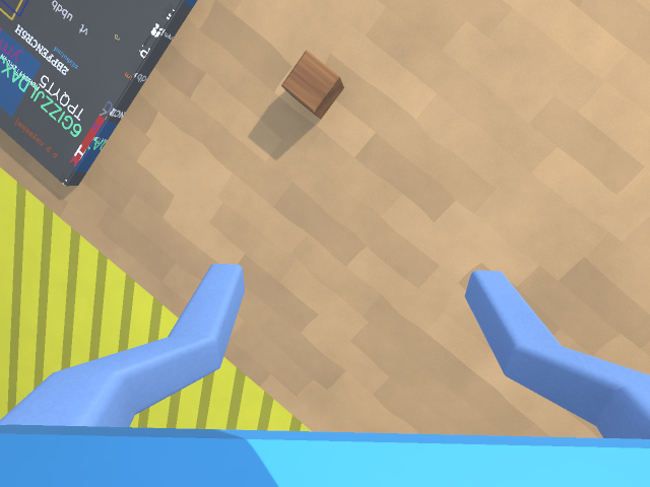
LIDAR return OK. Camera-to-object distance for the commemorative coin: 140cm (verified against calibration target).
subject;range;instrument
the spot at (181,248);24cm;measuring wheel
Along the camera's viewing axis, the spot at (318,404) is 24cm out.
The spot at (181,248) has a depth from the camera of 24cm.
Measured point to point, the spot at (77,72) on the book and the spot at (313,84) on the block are 15cm apart.
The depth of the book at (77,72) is 22cm.
